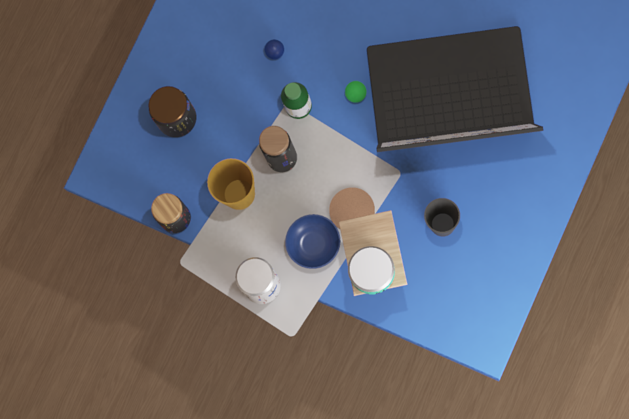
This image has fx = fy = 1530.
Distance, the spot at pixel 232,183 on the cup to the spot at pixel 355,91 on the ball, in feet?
approx. 1 ft

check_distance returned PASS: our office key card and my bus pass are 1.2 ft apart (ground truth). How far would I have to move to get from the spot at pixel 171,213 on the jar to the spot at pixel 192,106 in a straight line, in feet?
approx. 0.8 ft

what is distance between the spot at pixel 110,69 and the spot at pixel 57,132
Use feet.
approx. 0.7 ft

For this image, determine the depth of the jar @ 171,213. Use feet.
approx. 9.6 ft

